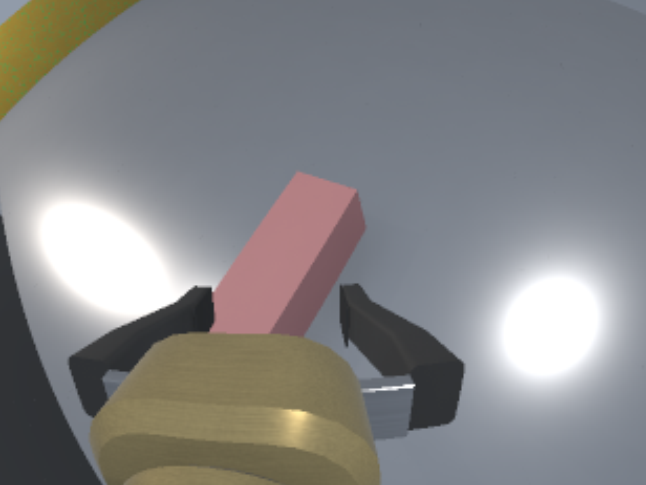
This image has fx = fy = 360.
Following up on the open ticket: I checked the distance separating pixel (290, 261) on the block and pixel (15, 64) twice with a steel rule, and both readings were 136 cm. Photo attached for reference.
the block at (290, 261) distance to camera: 24 cm.
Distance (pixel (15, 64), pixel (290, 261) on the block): 136 cm.
